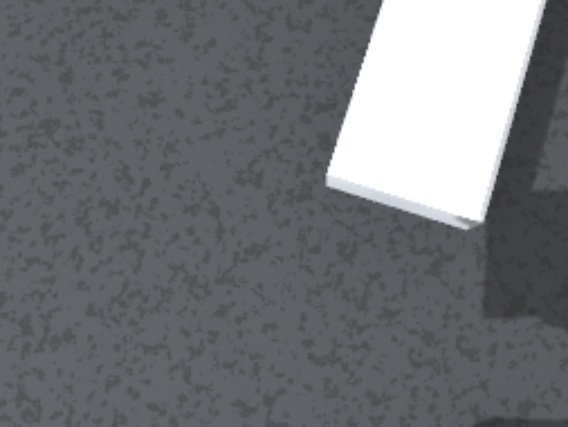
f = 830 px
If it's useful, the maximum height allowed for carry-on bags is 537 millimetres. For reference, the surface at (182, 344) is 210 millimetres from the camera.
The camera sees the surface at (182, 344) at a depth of 210 millimetres.
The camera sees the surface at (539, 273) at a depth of 207 millimetres.
